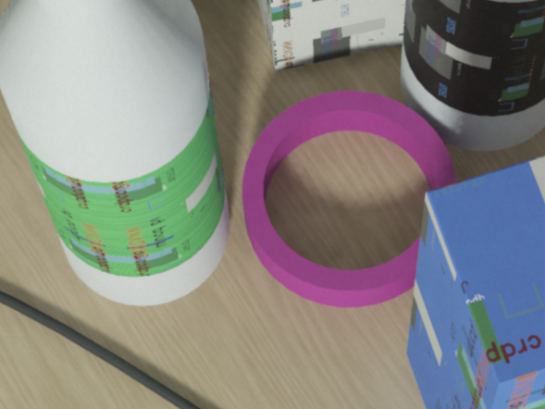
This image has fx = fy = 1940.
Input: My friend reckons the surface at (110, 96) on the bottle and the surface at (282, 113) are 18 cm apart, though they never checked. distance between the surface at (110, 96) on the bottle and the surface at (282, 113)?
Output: Estimated: 20 cm.
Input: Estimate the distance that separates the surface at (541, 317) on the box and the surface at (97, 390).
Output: Close to 26 cm.
